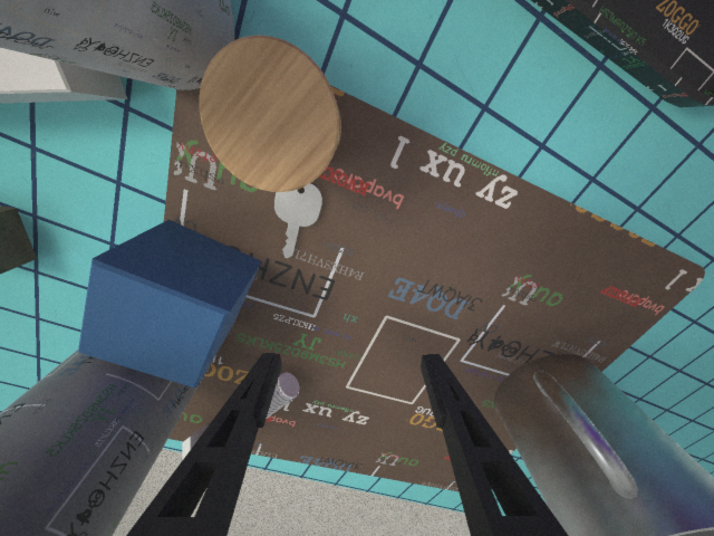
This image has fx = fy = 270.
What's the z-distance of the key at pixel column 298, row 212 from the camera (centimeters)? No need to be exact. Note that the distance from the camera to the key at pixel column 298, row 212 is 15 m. About 15 cm, going by the photo. Is 15 m a typo?
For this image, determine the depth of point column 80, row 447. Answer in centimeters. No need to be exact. roughly 11 cm
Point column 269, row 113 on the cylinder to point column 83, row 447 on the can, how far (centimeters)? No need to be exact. roughly 14 cm
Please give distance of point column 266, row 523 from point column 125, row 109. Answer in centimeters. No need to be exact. roughly 261 cm
